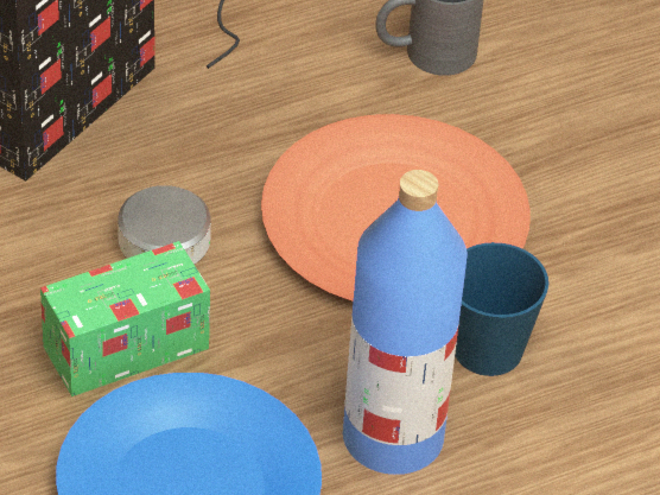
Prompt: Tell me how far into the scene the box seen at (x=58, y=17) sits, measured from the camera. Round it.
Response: 2.4 meters.

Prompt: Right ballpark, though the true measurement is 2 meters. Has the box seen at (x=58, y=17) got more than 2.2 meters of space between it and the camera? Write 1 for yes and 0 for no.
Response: 0

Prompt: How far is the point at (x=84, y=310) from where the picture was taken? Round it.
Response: 1.9 meters.

